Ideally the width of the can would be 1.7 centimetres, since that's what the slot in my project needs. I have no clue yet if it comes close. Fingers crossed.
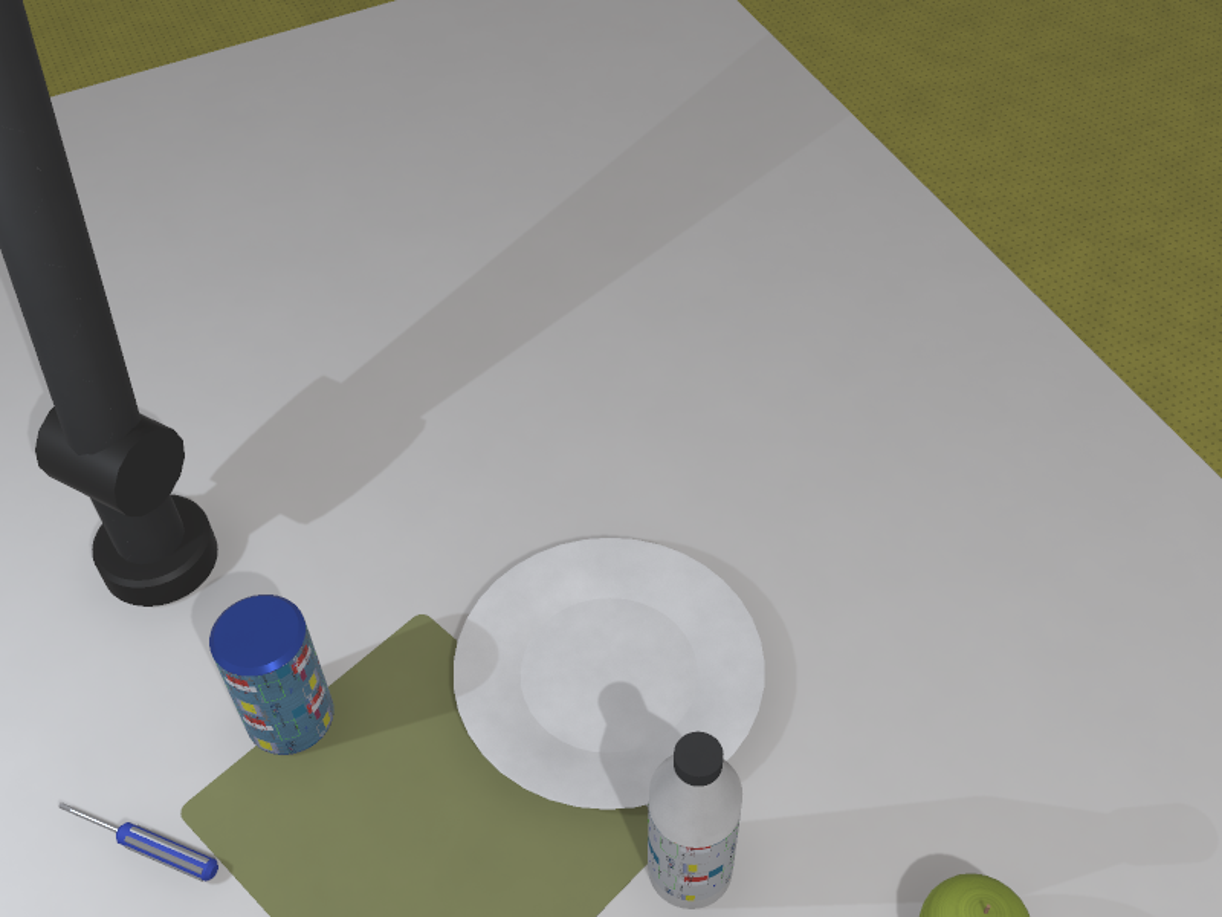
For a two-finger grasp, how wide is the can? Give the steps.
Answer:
Depth ≈ 94.8 cm
Edges: (230, 692), (316, 657)
Span in pixels = √((316 - 230)² + (692 - 657)²) = 93 px
Focal length ≈ 1360 px
Actual span = depth × span in pixels / focal length = 94.8 × 93 / 1360 = 6.5 cm
